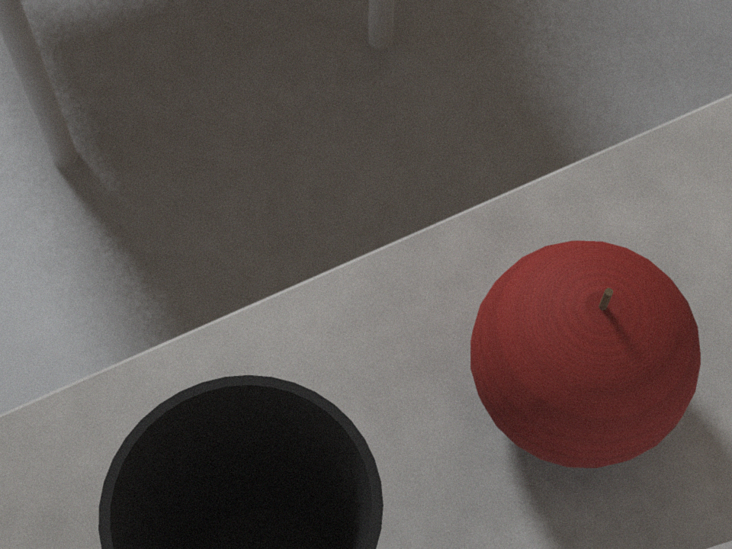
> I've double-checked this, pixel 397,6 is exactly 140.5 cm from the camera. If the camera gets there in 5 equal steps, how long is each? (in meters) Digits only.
0.281
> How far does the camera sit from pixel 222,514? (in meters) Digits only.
0.393
